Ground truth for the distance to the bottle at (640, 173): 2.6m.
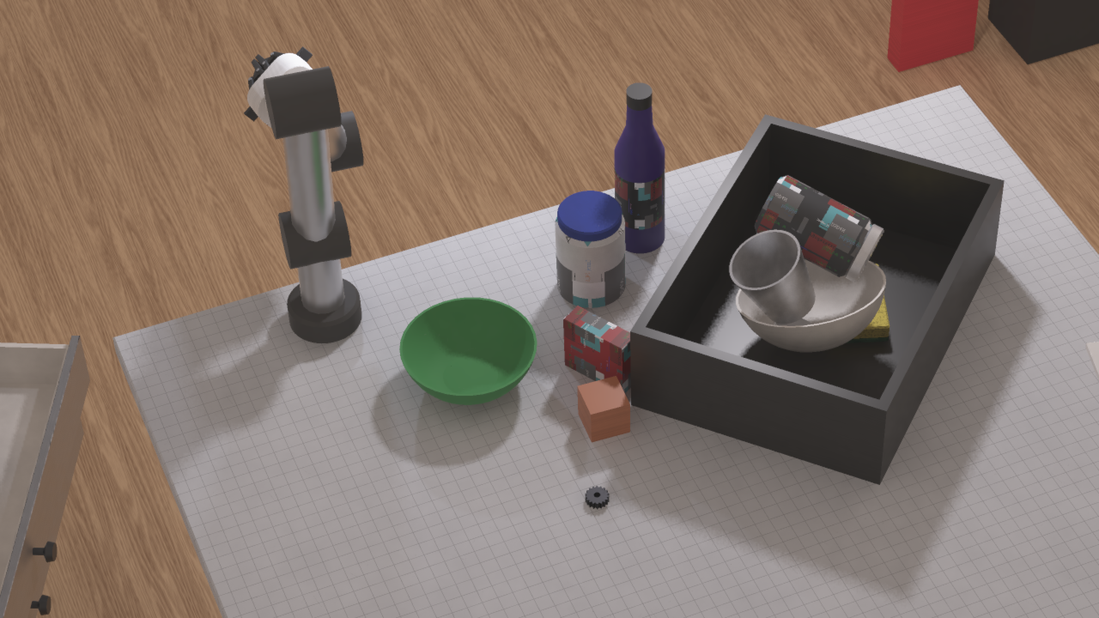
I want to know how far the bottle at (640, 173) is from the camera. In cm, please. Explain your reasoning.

Distance ~ 260.0 cm (given)
There's nothing to calculate: the depth is 260.0 cm.
